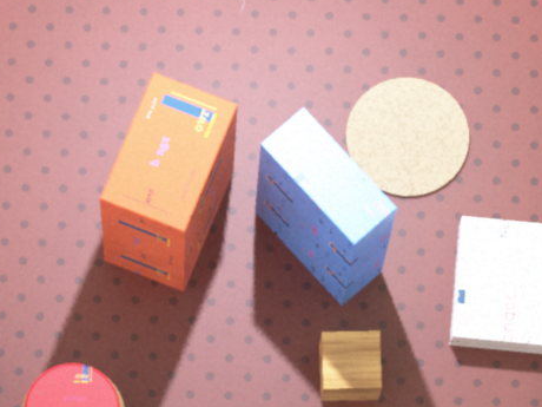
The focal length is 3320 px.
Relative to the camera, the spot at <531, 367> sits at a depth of 2.39 metres.
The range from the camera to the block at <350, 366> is 2.35 metres.
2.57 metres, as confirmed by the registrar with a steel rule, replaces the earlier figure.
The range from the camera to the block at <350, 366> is 2.57 metres.
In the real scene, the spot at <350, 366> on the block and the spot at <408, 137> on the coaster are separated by 0.21 metres, point to point.
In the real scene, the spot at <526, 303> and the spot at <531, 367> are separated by 0.05 metres, point to point.
